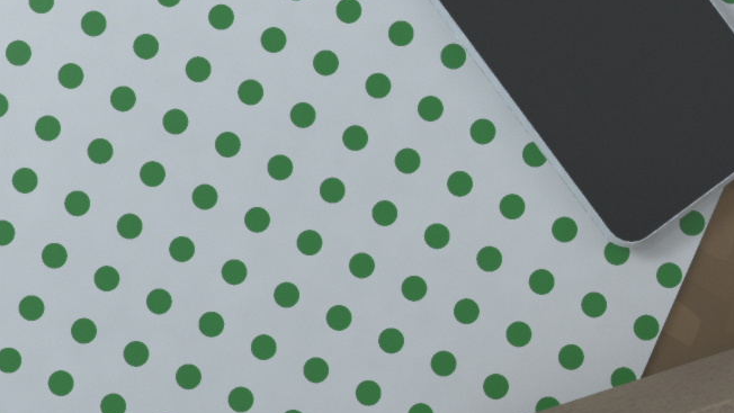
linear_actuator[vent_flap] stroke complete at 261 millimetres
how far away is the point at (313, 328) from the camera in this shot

760 millimetres

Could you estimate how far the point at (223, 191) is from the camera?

757 millimetres

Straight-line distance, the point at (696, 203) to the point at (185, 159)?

167 millimetres

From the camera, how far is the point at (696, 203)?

758 millimetres

